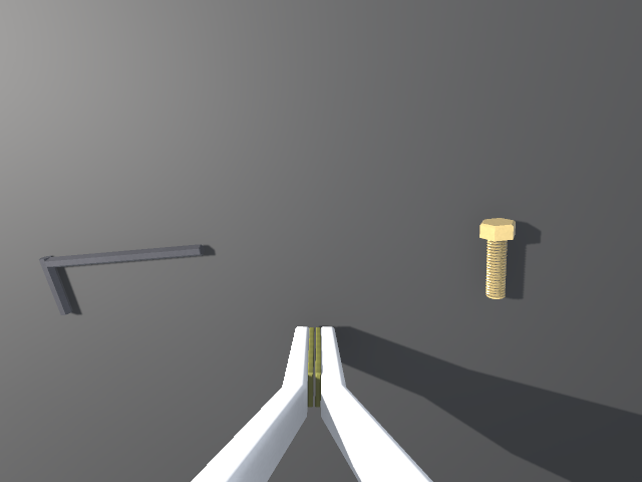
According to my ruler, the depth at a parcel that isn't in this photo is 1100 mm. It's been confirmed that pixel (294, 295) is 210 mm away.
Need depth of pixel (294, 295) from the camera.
210 mm

